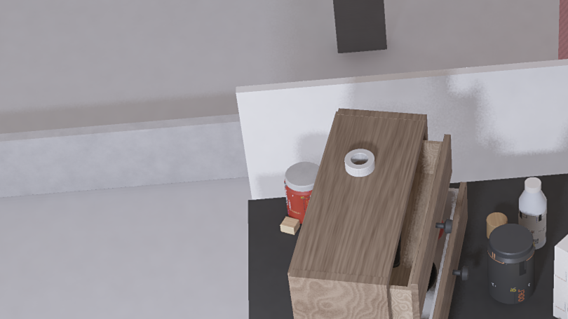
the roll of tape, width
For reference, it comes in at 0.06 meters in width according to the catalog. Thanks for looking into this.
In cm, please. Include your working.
True span ≈ 6.0 cm (as stated)
No estimate is needed, so the answer is 6.0 cm.
